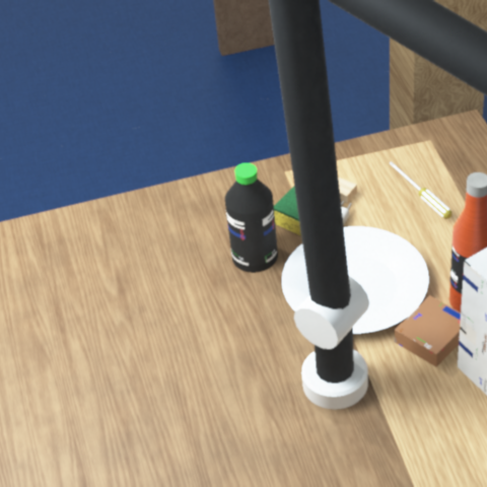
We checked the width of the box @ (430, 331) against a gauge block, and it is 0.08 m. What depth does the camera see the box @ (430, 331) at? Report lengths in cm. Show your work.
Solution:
Physical span = 8.0 cm (from the question)
Edges: (409, 316), (457, 345)
Apparent span = √((457 - 409)² + (345 - 316)²) = 56 px
Focal length ≈ 1230 px
Depth = focal length · physical span / apparent span = 1230 · 8.0 / 56 = 175.7 cm
